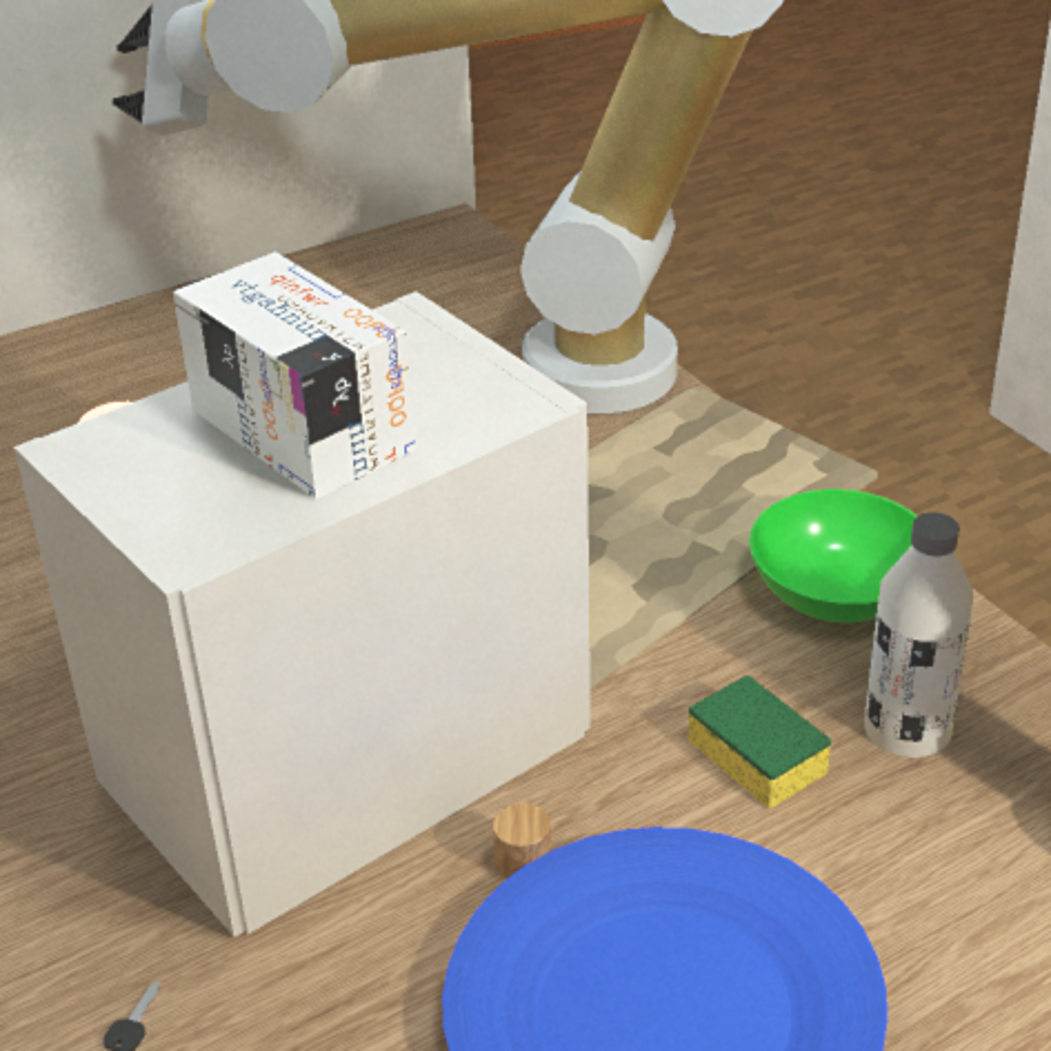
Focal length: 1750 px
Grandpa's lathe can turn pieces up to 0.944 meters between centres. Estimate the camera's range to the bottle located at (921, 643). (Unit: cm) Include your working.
Real size ≈ 5.8 cm
Edges: (877, 628), (965, 641)
Size in pixels = √((965 - 877)² + (641 - 628)²) = 89 px
Distance from the camera = focal length × real size / size in pixels = 1750 × 5.8 / 89 = 114.0 cm
